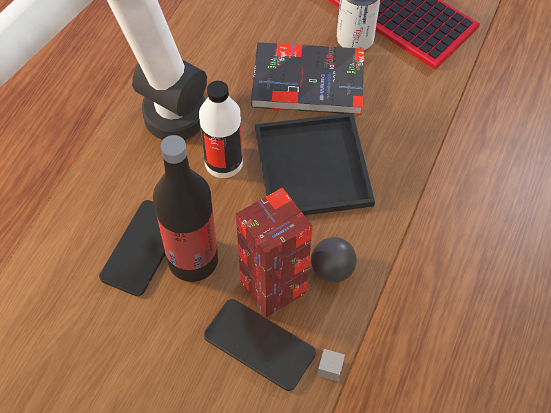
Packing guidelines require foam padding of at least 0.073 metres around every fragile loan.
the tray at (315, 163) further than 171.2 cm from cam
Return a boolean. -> false
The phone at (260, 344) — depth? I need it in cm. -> 119.2 cm
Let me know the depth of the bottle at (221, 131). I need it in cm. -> 123.3 cm
